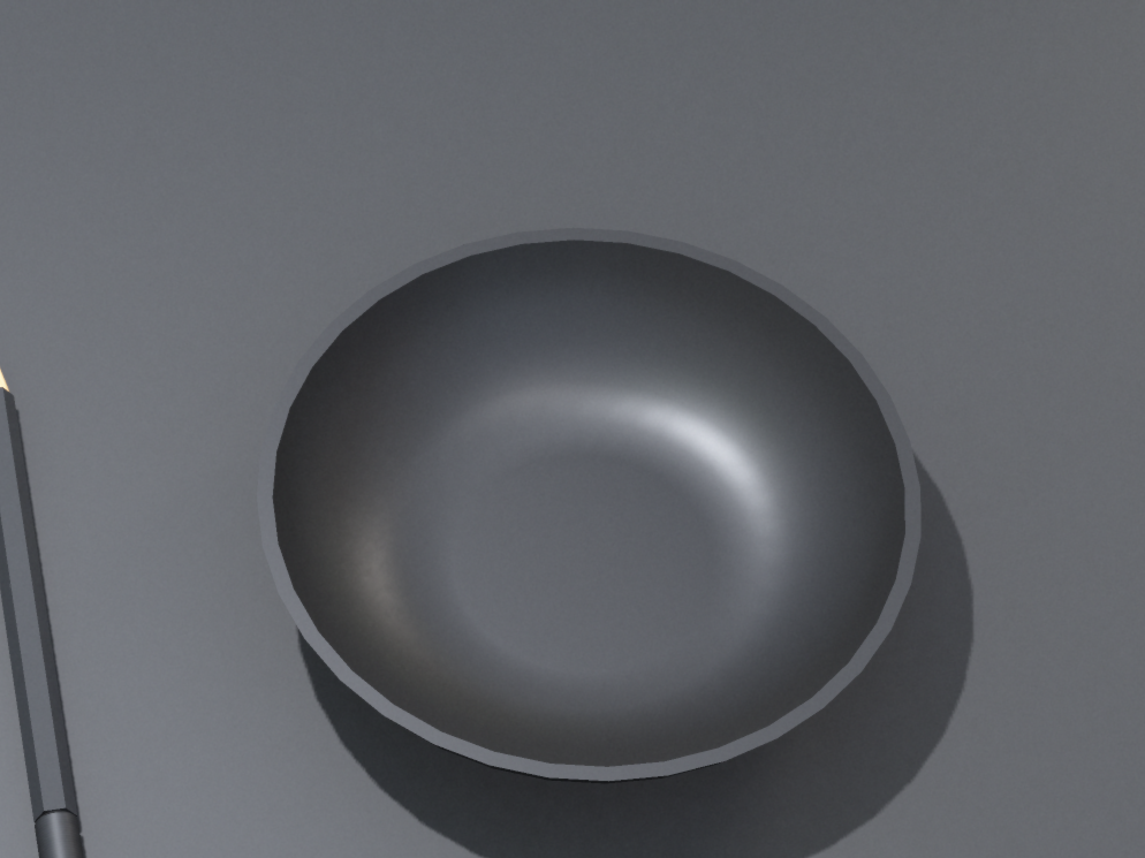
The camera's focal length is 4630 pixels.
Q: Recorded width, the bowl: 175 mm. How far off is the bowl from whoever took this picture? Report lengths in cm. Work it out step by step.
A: Physical size ≈ 17.5 cm (from the question)
Edge pixels: (258, 505), (919, 505)
Apparent size = 919 - 258 = 661 px
Distance = focal length · physical size / apparent size = 4630 · 17.5 / 661 = 122.6 cm
